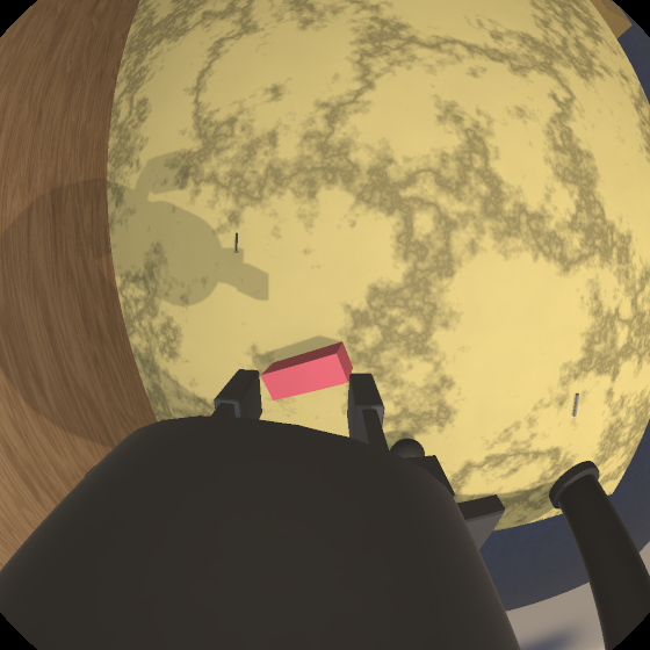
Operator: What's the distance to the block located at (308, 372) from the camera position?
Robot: 0.242 m.
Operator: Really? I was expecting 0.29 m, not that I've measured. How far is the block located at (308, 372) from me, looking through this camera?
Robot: 0.242 m.
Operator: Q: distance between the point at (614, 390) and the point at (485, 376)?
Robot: 0.216 m.
